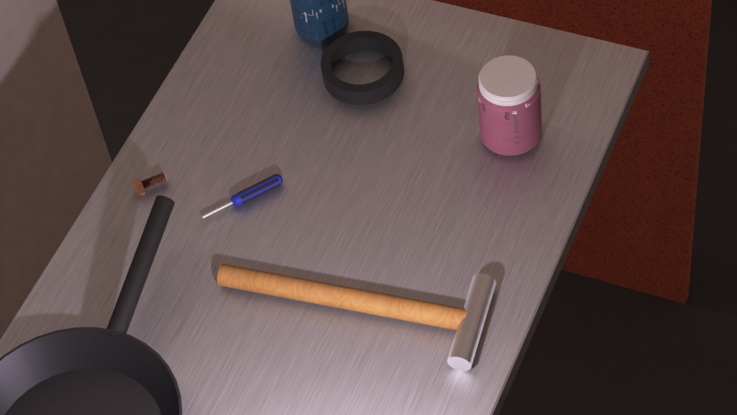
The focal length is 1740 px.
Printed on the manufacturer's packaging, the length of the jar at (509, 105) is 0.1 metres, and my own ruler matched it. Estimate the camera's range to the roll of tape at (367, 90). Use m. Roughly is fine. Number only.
1.8

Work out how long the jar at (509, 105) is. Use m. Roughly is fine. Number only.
0.1

